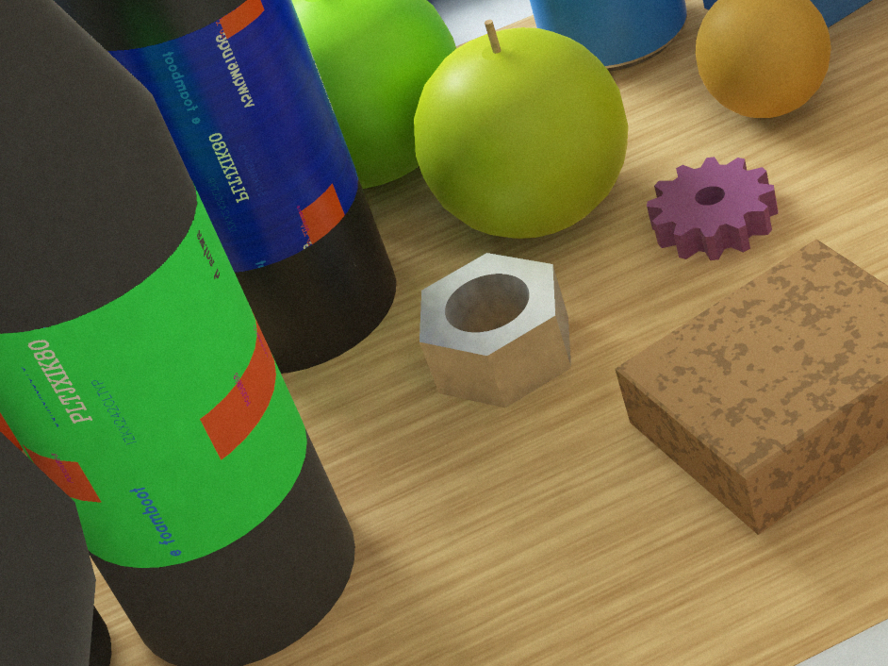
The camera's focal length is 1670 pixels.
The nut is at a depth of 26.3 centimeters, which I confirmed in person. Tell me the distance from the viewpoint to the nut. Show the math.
Depth = 26.3 cm (as stated)
No estimate is needed, so the answer is 26.3 cm.
